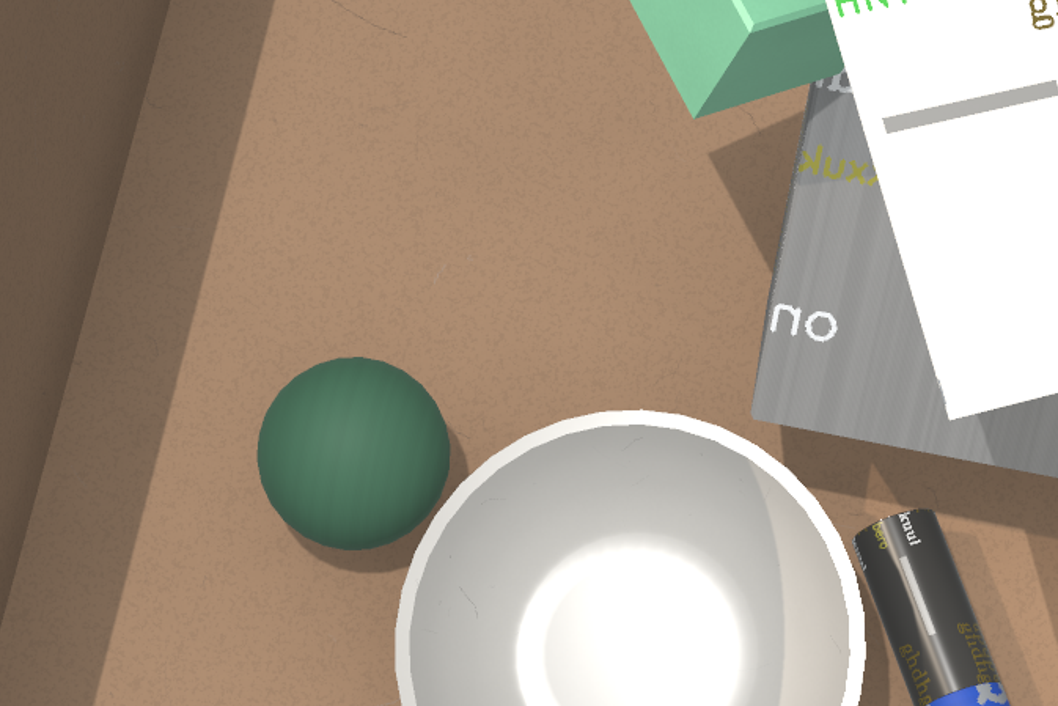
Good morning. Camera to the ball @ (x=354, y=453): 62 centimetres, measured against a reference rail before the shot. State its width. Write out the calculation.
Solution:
Depth: about 62.0 cm (given)
Edge pixels: (258, 453), (448, 453)
Apparent size = 448 - 258 = 190 px
Focal length: about 3160 px
True size = depth * apparent size / focal length = 62.0 * 190 / 3160 = 3.7 cm
